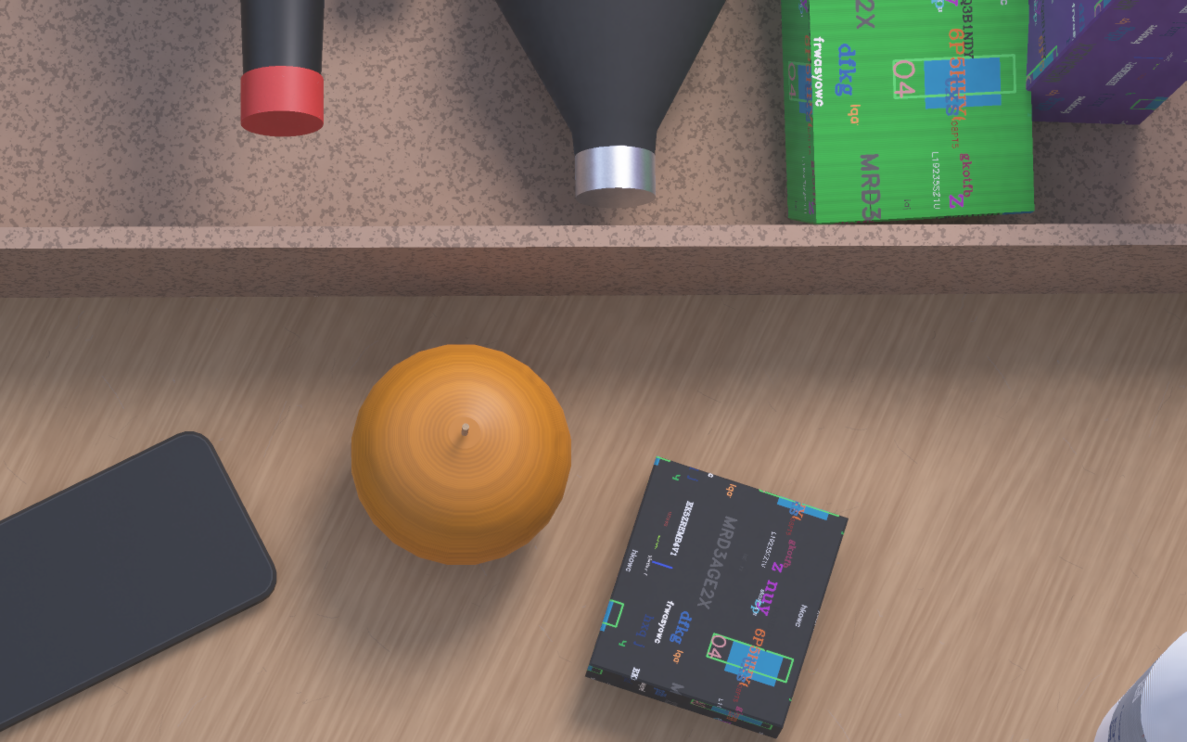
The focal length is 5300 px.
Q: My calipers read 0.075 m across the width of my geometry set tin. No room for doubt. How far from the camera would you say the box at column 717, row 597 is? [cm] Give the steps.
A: Actual size ≈ 7.5 cm
Endpoints: (620, 566), (813, 628)
Size in pixels = sqrt((813 - 620)^2 + (628 - 566)^2) = 203 px
Distance from the camera = focal length * actual size / size in pixels = 5300 * 7.5 / 203 = 195.8 cm
